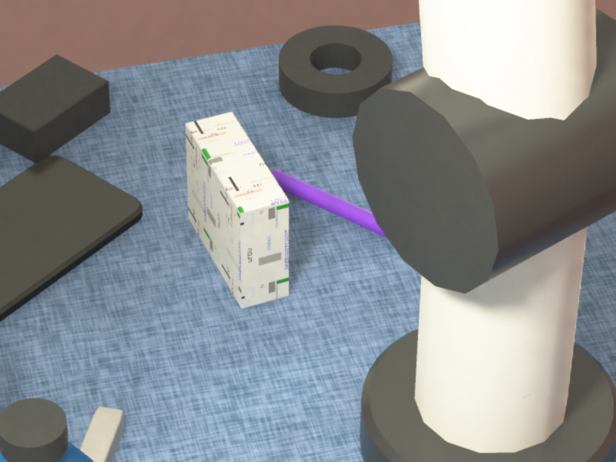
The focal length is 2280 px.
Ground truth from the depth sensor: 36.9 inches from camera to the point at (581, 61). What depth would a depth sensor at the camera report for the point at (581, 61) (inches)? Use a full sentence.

The camera sees the point at (581, 61) at a depth of 36.9 inches.

